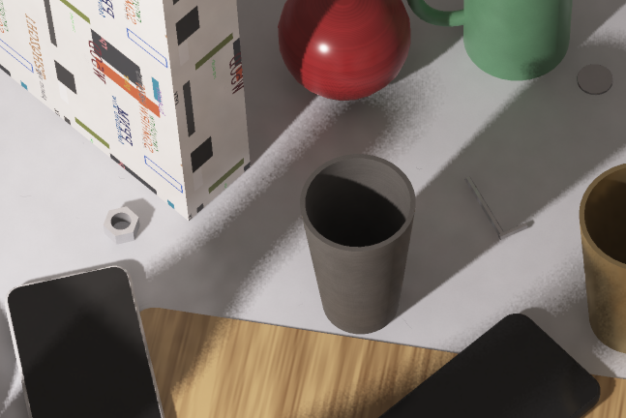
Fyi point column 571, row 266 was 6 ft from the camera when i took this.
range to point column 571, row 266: 6 ft
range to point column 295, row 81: 6 ft
